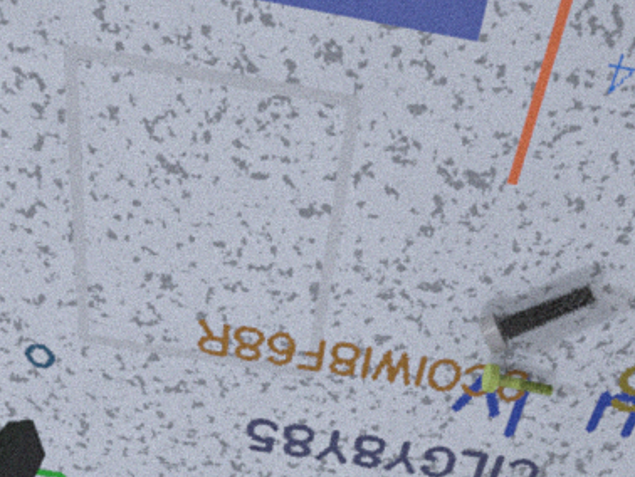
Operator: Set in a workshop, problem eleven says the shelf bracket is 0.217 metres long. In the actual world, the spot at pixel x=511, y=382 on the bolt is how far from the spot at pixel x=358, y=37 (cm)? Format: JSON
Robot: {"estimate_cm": 11.8}
